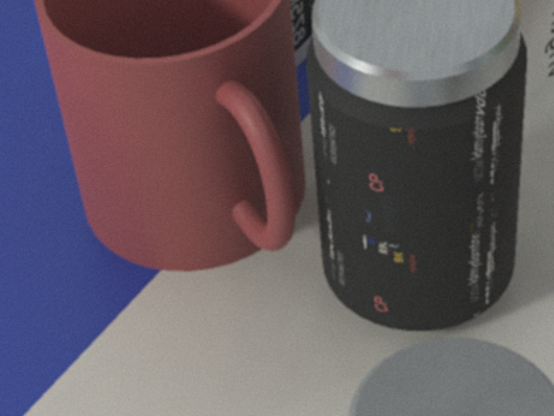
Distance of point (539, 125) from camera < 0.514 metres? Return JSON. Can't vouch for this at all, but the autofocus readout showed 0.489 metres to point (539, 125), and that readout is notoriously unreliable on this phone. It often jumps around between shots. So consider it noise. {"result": false}
